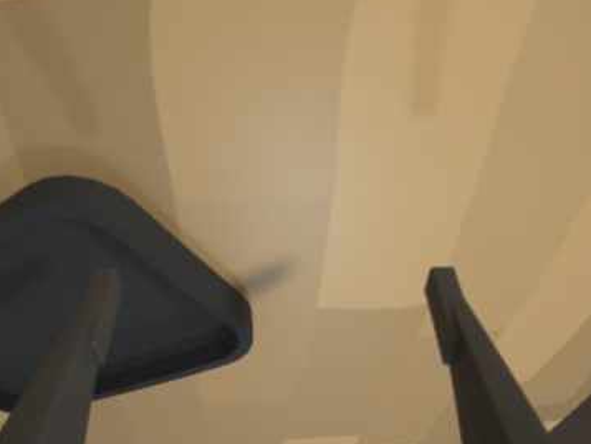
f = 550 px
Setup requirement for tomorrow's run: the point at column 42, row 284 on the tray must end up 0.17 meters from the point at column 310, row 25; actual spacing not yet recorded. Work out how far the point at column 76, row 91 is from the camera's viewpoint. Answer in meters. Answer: around 0.133 meters
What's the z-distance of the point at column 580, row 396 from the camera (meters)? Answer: around 0.334 meters
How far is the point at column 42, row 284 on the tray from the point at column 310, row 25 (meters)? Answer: around 0.138 meters
